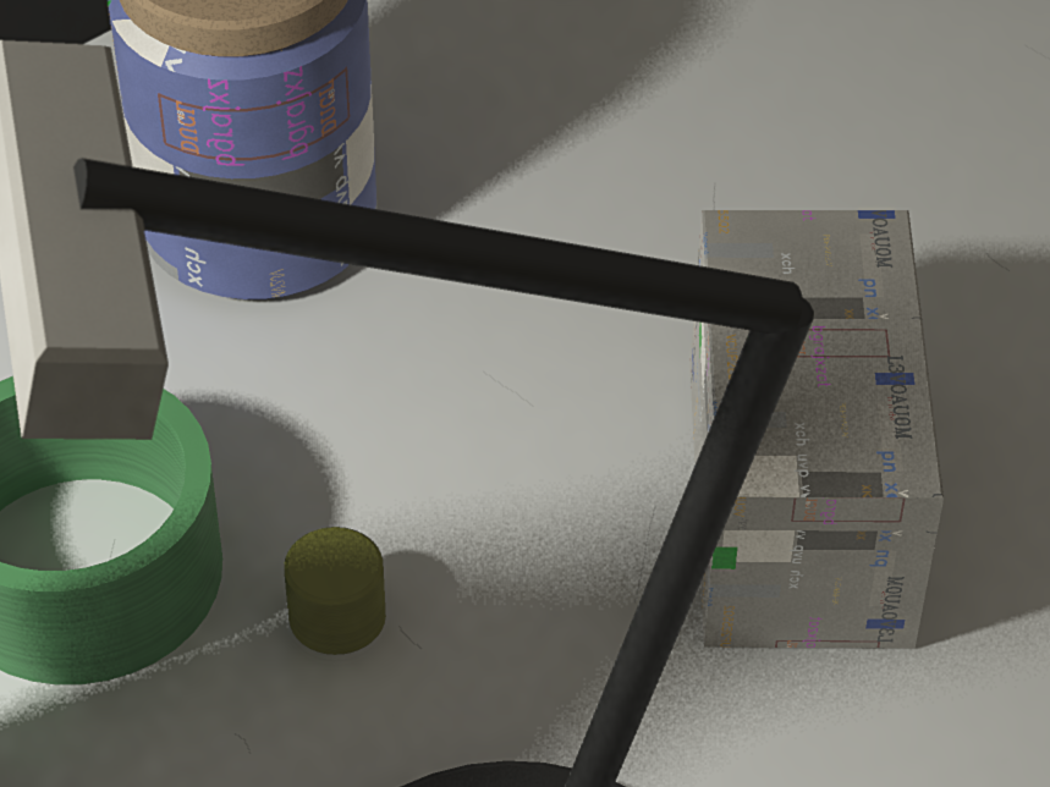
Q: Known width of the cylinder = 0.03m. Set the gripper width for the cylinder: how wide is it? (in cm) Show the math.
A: Actual span ≈ 3.0 cm (your figure)
Answer: 3.0 cm
